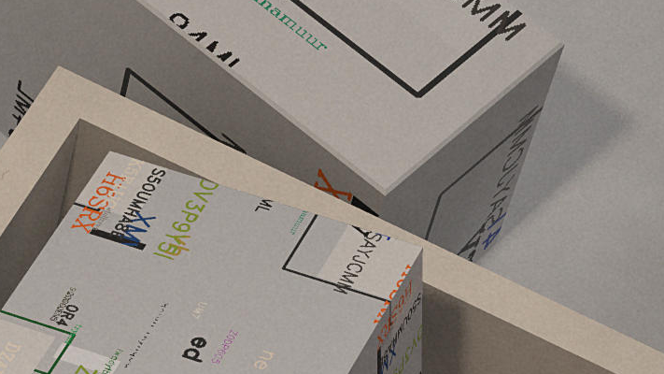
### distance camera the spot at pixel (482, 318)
Somewhere near 0.866 m.

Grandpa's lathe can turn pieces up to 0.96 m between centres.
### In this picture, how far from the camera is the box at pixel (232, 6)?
It's about 0.905 m away.

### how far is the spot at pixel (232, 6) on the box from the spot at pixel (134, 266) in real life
About 0.1 m.

